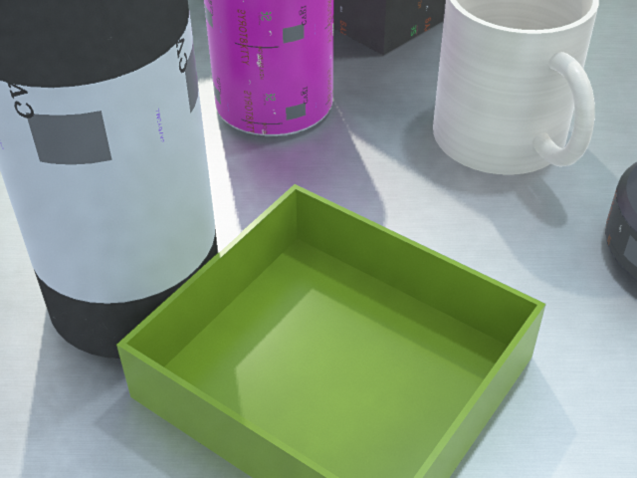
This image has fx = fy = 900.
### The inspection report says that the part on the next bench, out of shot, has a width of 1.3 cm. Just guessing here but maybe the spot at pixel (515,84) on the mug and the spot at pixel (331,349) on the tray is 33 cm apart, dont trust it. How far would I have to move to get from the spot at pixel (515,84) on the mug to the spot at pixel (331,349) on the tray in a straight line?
17.3 cm.

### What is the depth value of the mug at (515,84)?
47.5 cm.

